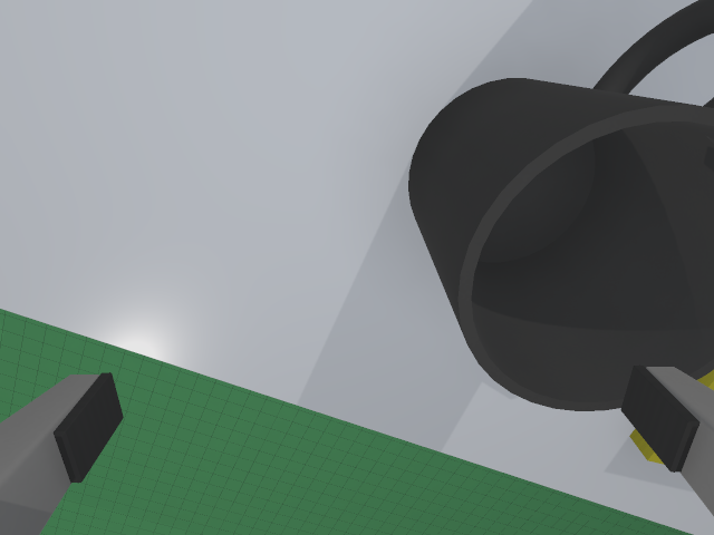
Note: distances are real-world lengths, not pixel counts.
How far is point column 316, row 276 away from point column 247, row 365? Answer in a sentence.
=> They're about 59 mm apart.
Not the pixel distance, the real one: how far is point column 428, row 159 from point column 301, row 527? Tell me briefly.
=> About 1283 mm.
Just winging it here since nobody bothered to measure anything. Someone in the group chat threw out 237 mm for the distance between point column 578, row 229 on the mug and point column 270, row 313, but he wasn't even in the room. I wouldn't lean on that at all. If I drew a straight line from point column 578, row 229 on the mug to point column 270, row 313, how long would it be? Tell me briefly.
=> 135 mm
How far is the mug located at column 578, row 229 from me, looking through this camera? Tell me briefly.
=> 179 mm or so.
